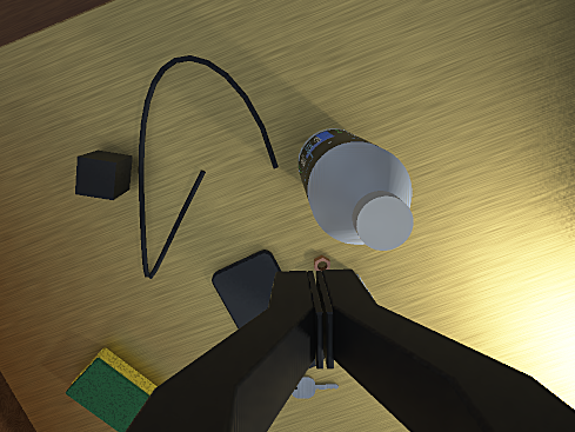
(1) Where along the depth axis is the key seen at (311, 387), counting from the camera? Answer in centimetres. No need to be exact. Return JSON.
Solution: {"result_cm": 50}
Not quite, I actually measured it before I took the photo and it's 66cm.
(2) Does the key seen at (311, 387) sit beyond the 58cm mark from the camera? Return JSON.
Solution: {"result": true}
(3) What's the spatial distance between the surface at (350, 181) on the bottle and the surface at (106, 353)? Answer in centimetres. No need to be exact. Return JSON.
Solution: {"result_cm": 48}
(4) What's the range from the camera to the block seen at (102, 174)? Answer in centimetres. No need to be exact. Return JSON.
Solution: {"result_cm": 51}
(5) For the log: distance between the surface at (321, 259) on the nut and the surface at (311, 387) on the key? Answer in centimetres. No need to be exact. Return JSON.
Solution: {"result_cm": 21}
